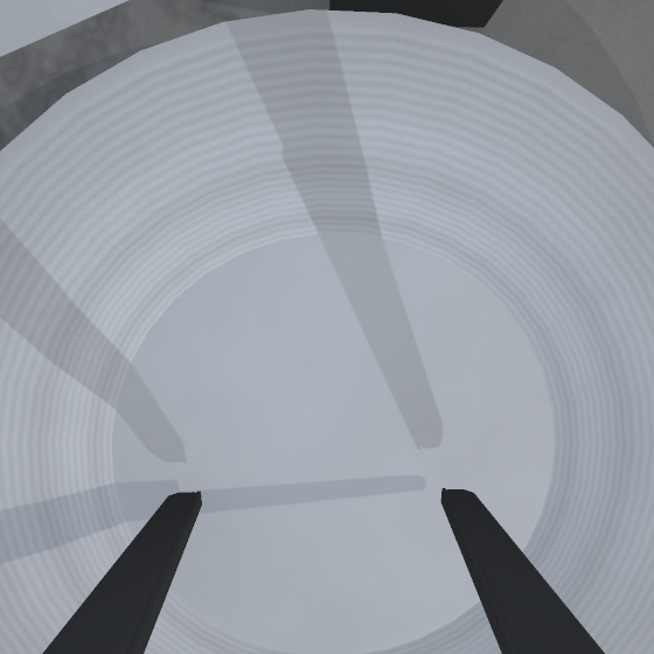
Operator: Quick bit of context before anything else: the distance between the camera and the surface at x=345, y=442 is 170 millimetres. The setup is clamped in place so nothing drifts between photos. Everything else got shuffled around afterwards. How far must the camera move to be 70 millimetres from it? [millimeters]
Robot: 100 millimetres
